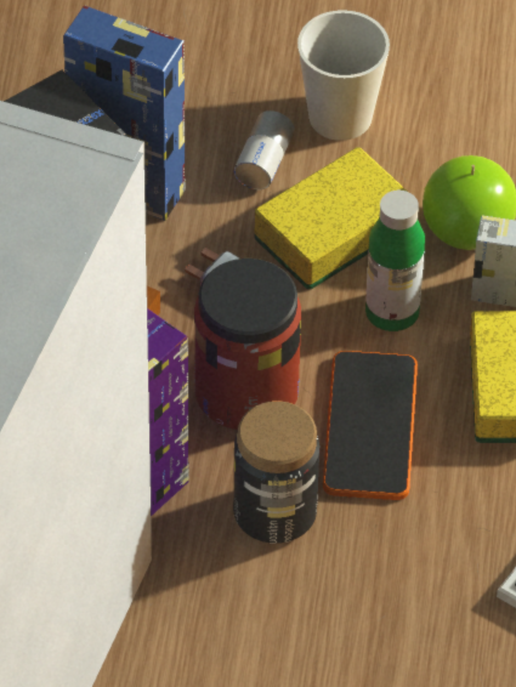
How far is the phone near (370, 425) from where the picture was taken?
2.95 metres.
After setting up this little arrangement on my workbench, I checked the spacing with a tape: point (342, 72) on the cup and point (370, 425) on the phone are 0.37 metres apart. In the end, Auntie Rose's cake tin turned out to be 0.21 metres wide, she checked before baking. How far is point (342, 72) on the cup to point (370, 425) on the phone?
0.37 metres.
